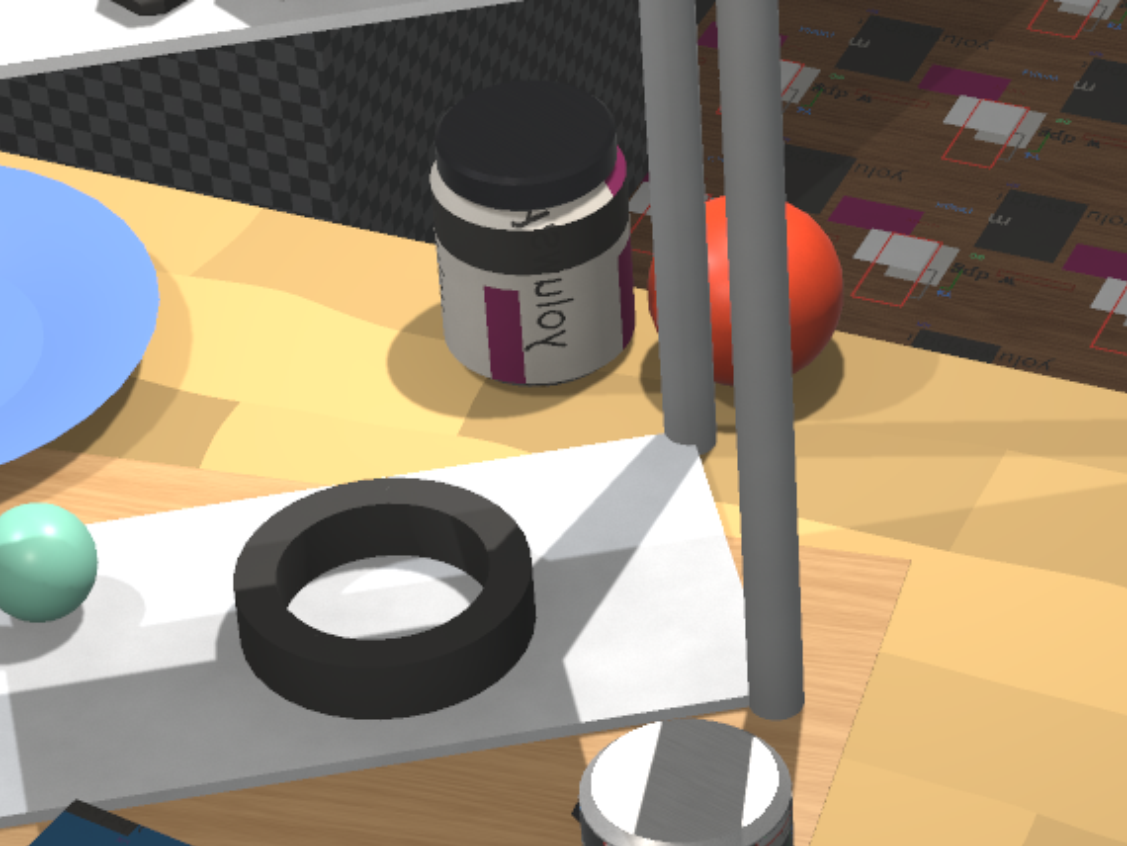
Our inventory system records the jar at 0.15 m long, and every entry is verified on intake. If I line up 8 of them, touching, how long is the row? 1.2 m.
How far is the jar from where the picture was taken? 2.6 m.
